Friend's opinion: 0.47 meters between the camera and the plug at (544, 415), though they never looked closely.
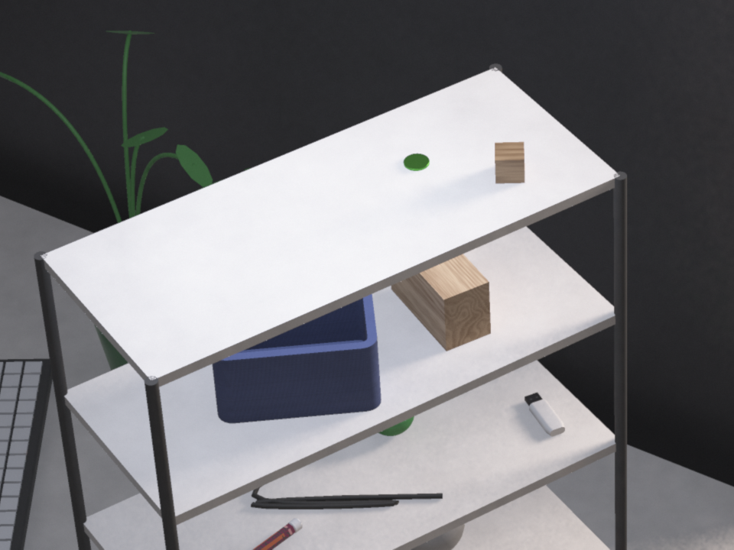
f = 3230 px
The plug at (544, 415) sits 2.62 meters from the camera.
